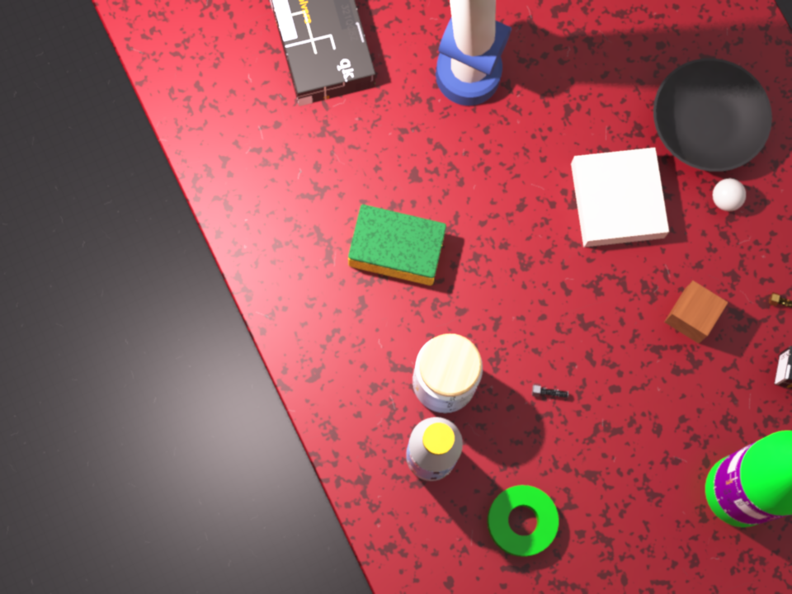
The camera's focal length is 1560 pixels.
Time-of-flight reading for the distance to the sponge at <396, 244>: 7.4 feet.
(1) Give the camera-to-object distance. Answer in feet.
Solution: 7.4
